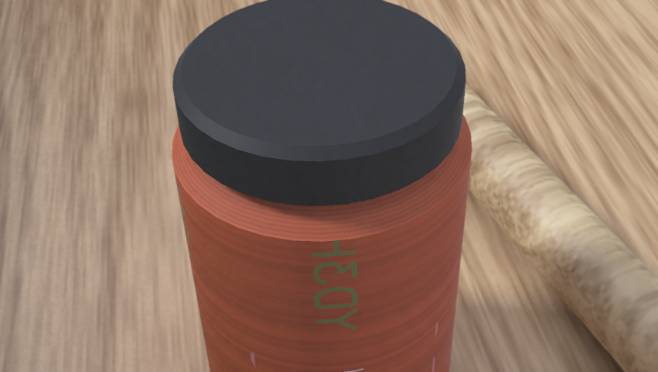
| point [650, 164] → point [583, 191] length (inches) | 1.2 |
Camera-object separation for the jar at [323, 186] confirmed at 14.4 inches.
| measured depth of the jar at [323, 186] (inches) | 14.4 |
